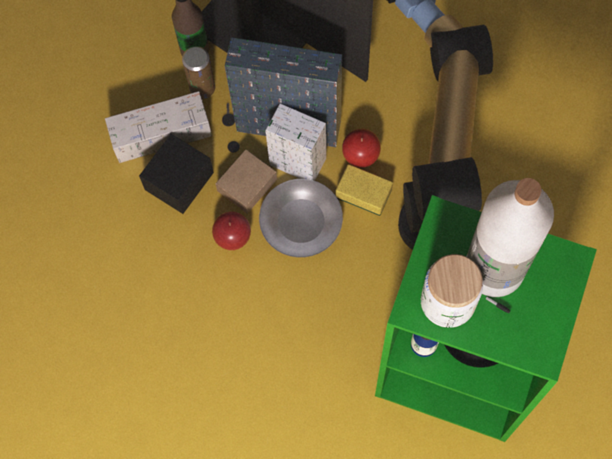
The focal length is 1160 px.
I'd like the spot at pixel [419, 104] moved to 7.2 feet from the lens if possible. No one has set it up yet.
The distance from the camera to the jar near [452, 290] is 5.1 feet.
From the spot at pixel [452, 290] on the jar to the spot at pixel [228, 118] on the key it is 3 feet.
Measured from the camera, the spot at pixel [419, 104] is 7.8 feet away.
